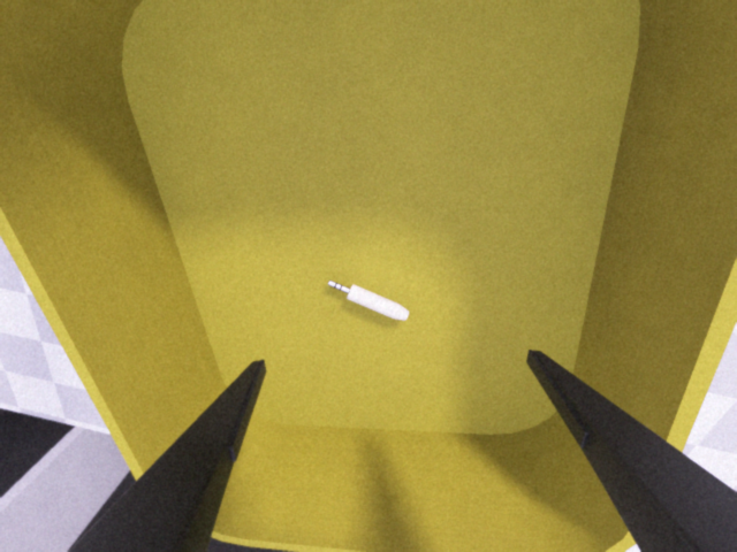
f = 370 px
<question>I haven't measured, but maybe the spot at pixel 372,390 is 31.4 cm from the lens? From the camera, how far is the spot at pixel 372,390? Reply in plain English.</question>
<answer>Depth: 26.5 cm.</answer>
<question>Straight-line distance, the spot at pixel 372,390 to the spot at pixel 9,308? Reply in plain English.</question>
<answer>It comes to 28.2 cm.</answer>
